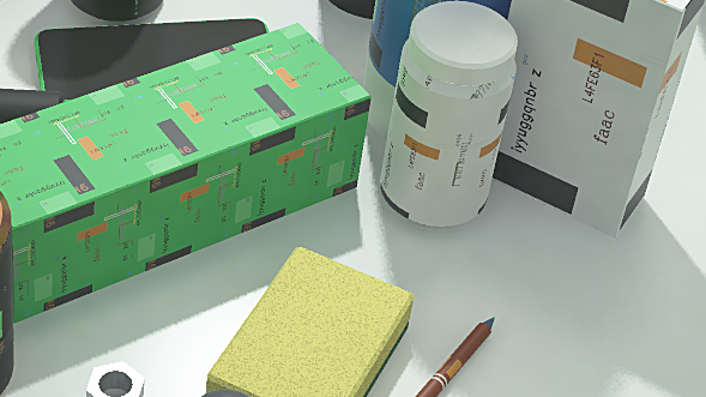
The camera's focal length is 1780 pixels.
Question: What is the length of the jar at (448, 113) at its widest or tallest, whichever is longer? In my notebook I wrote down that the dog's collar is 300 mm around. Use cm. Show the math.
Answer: Depth ≈ 96.4 cm
Endpoints: (430, 224), (469, 3)
Apparent size = √((469 - 430)² + (224 - 3)²) = 224 px
Physical size = depth × apparent size / focal length = 96.4 × 224 / 1780 = 12.1 cm
